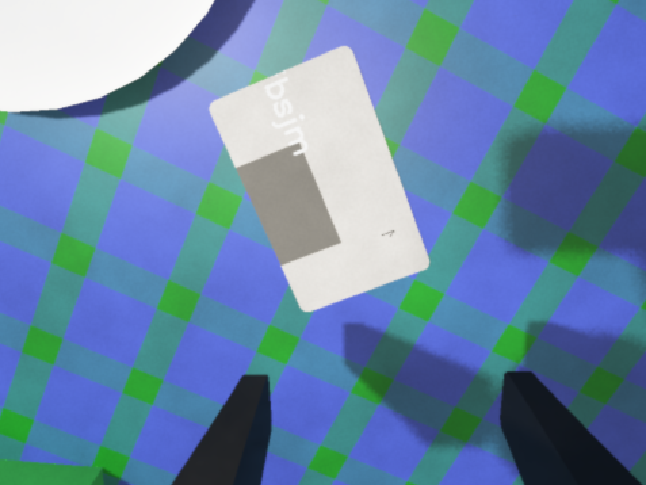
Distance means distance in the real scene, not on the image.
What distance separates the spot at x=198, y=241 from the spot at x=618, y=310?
Around 16.7 centimeters.
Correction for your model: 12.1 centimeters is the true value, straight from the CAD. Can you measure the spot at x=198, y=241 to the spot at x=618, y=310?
I get 12.1 centimeters.
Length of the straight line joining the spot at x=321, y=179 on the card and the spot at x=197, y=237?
It comes to 3.8 centimeters.
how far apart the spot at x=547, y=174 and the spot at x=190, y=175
Straight line: 9.5 centimeters.
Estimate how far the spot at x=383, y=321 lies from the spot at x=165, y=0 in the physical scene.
Straight line: 9.8 centimeters.
